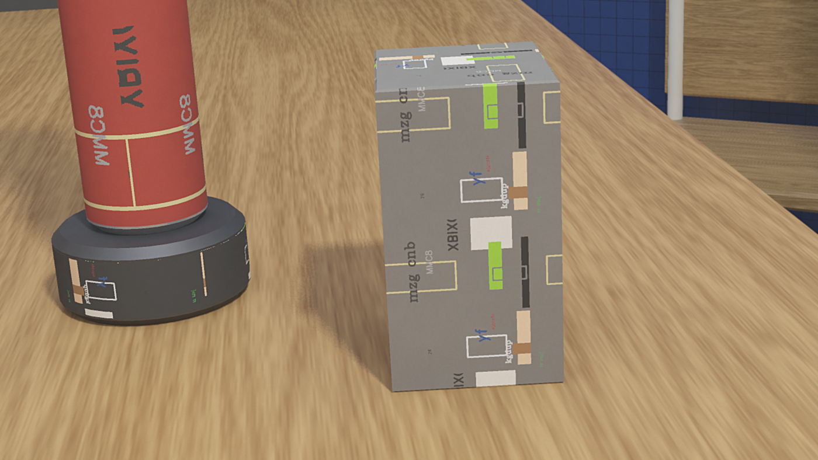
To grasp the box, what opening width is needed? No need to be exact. Roughly 6 centimetres
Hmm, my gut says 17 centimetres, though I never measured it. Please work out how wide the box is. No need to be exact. Roughly 6 centimetres
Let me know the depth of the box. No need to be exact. Roughly 46 centimetres
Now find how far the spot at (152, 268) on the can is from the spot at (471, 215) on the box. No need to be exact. Roughly 15 centimetres
